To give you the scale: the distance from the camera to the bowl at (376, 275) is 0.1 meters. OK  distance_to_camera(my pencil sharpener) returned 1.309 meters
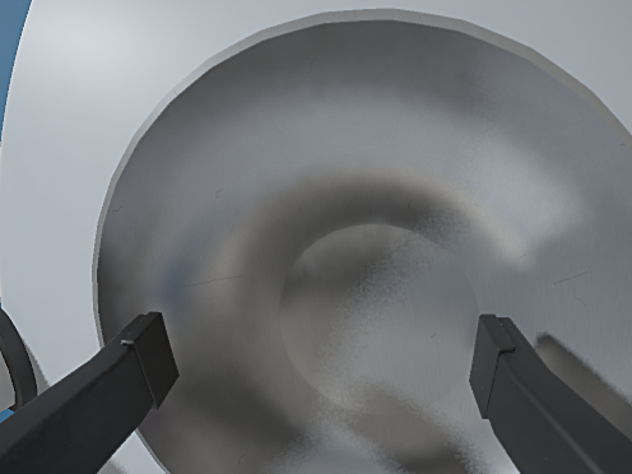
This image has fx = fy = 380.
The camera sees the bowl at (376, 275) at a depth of 0.1 meters.
